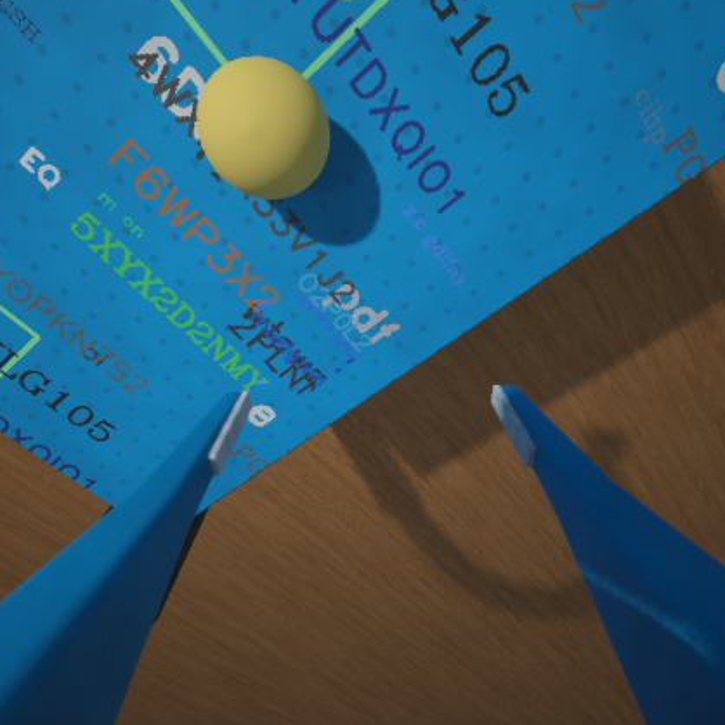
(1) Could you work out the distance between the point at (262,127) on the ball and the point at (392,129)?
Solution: Approximately 7.8 cm.
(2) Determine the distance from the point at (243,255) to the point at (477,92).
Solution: Around 15.3 cm, point to point.
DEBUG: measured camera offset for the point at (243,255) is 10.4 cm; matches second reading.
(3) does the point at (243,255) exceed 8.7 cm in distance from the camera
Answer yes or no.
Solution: yes
